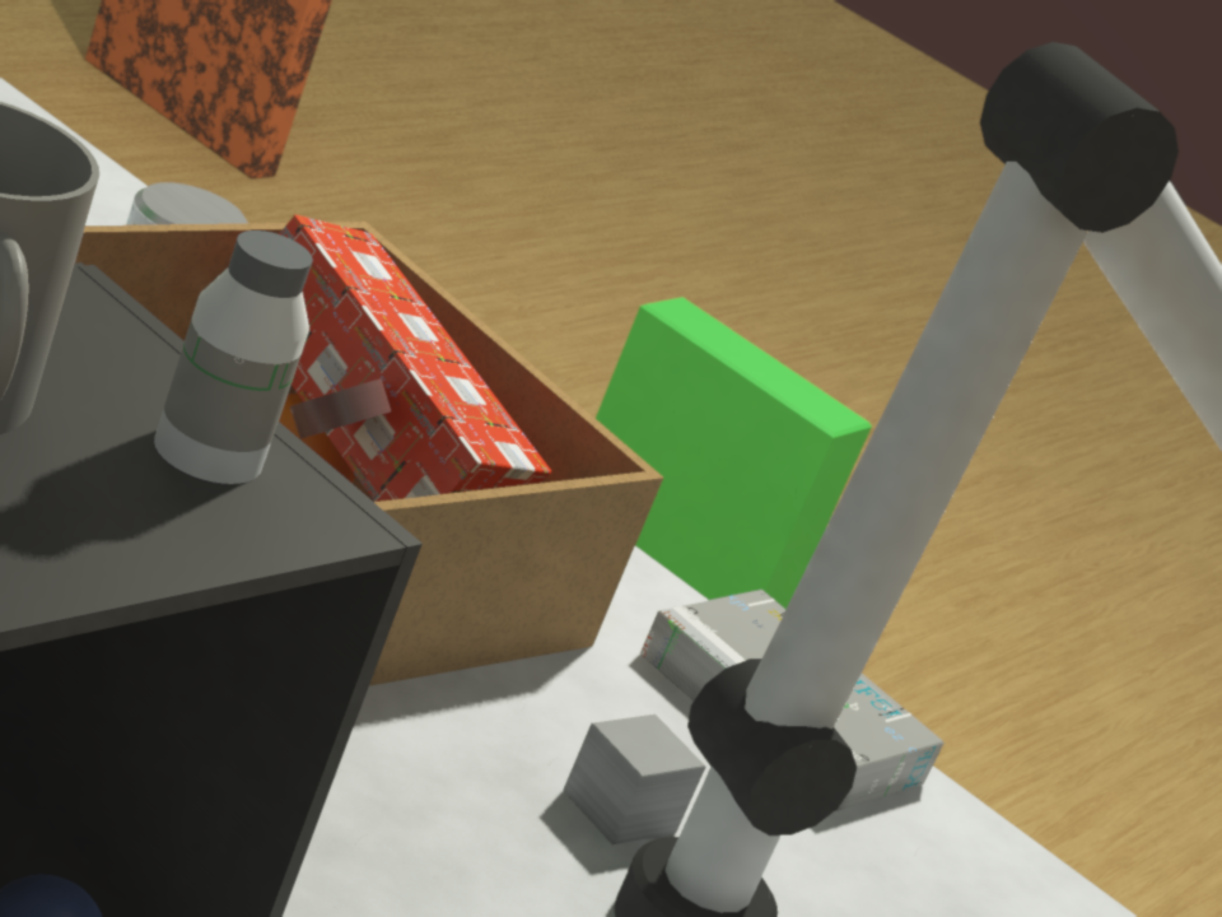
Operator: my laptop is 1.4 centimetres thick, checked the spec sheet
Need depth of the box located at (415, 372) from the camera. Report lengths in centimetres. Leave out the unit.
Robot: 146.8
